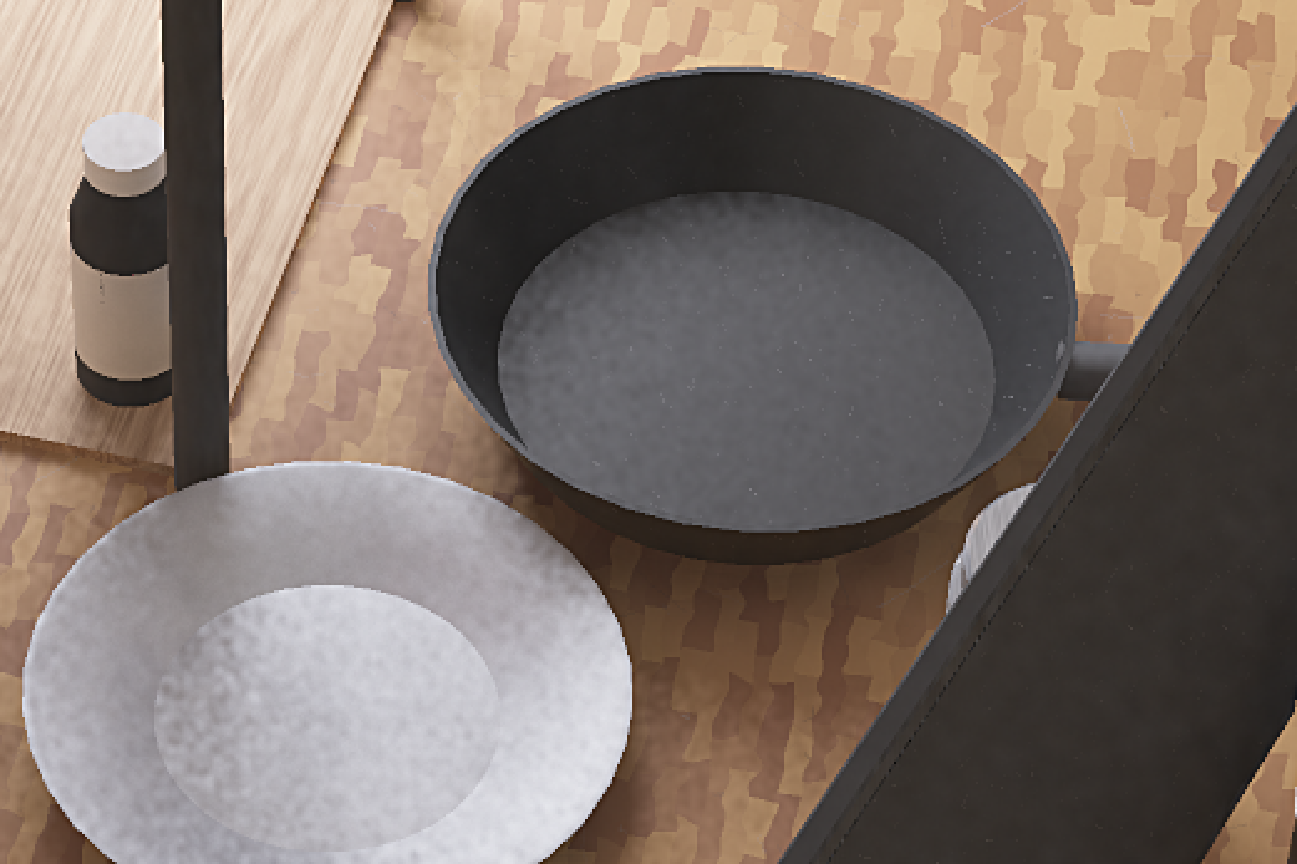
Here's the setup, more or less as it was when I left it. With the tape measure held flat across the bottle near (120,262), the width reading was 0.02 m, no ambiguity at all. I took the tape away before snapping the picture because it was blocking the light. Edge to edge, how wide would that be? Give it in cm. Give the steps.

True size ≈ 2.0 cm (given)
No estimate is needed, so the answer is 2.0 cm.
